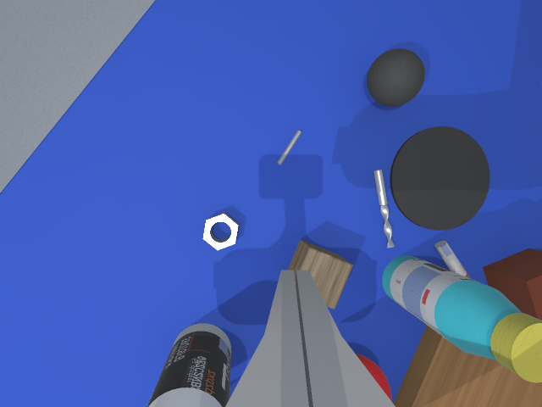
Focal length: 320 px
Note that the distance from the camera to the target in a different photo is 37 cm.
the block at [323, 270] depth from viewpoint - 24 cm.
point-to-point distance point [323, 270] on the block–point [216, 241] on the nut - 9 cm.
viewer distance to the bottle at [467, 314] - 19 cm.
